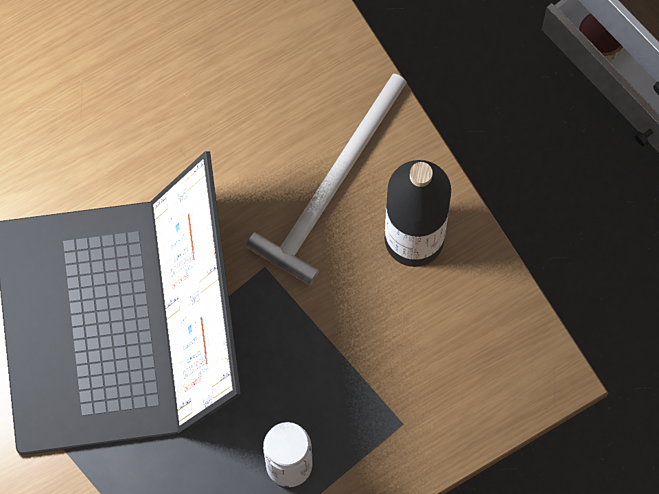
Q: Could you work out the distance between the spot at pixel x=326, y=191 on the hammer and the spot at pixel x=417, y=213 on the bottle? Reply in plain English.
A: Approximately 0.27 meters.
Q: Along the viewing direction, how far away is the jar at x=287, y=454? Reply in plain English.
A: About 3.33 meters.
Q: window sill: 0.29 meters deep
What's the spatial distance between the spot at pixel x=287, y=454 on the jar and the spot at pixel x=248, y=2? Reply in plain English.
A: That's roughly 0.74 meters.
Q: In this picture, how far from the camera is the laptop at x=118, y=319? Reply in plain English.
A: Depth: 3.52 meters.
